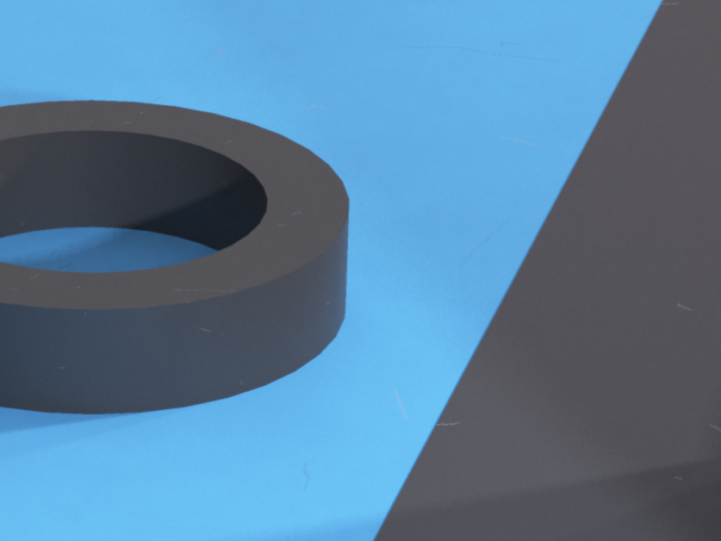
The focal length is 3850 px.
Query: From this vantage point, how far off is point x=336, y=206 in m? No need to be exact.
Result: 0.83m
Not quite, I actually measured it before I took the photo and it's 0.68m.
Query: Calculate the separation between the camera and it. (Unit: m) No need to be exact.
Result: 0.68m
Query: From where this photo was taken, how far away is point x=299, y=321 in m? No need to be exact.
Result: 0.66m
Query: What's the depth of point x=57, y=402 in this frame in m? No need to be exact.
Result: 0.65m
